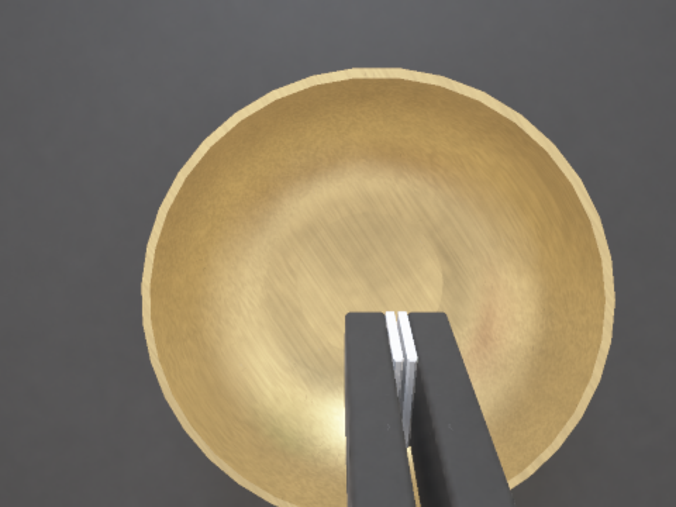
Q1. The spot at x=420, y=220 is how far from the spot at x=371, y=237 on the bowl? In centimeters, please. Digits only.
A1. 2.2

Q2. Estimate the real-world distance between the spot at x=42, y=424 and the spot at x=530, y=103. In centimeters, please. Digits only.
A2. 26.7

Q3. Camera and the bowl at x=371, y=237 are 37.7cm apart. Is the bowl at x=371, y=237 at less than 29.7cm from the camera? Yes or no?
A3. No.

